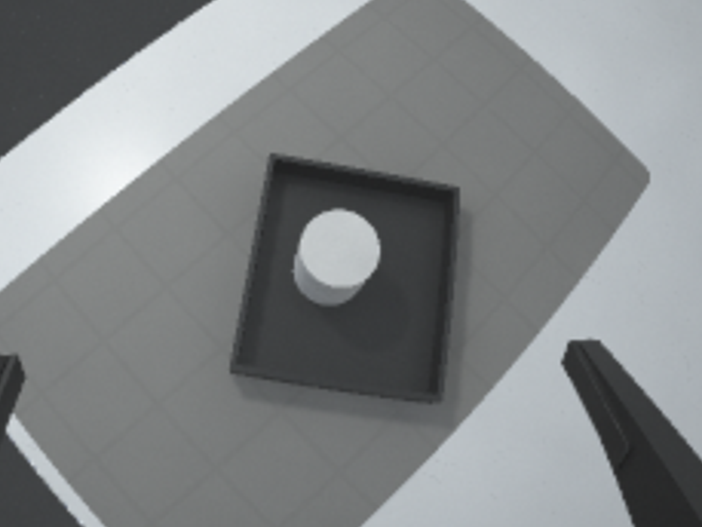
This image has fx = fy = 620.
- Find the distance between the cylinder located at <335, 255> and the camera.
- 346 millimeters
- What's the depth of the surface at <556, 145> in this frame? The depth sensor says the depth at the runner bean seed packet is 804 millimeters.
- 455 millimeters
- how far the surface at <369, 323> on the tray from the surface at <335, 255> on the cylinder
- 64 millimeters
